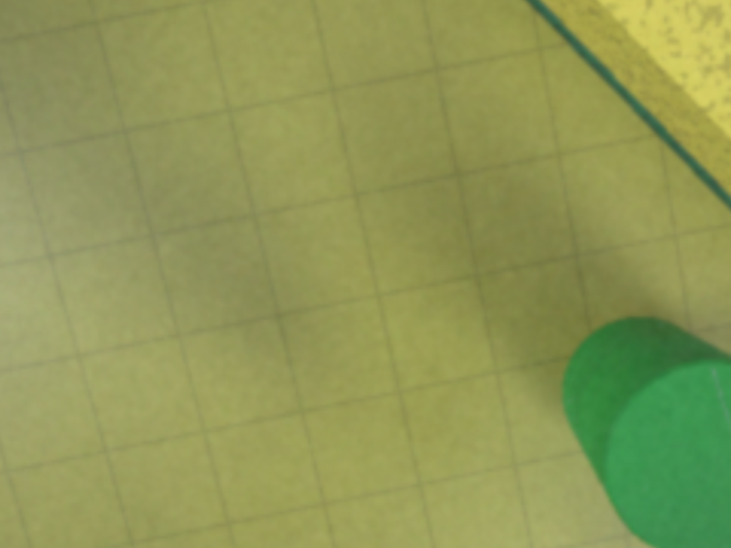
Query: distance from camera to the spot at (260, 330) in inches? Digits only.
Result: 5.3
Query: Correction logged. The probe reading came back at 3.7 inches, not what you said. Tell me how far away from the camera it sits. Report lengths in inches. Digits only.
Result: 3.7
